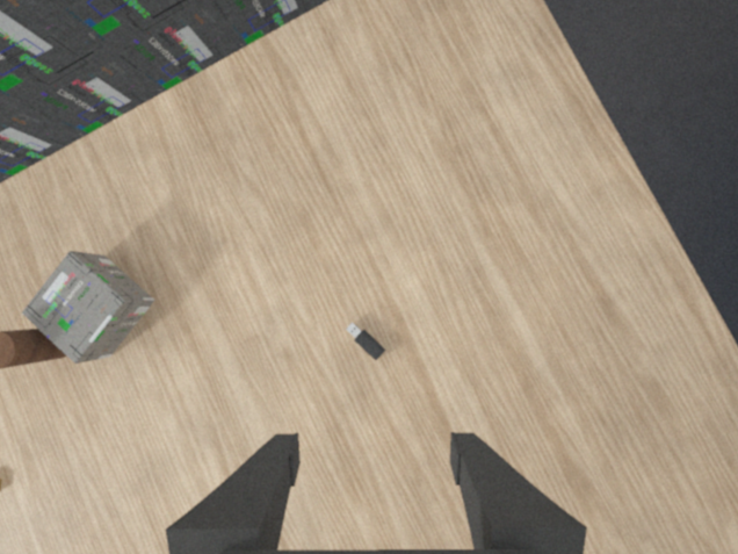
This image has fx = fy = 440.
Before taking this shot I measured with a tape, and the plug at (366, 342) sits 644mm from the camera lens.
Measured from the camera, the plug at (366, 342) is 644mm away.
